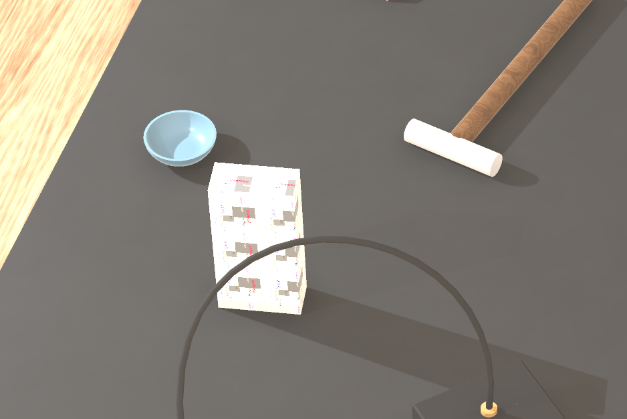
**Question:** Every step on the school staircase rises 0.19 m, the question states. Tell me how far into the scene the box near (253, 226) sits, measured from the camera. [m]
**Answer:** 3.03

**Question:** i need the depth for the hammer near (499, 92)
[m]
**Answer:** 3.31

